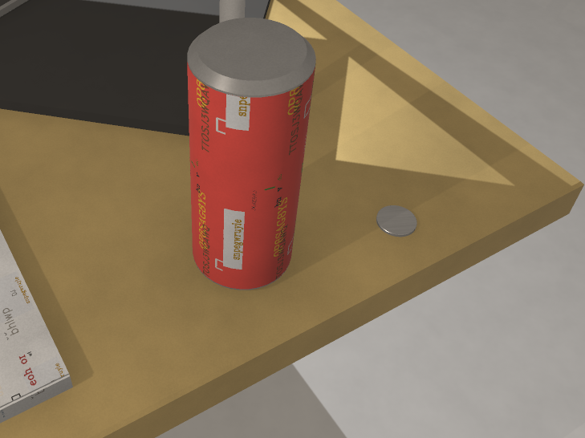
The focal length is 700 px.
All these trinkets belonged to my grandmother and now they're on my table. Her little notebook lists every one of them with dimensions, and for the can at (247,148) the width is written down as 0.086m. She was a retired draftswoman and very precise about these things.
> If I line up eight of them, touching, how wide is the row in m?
0.688m
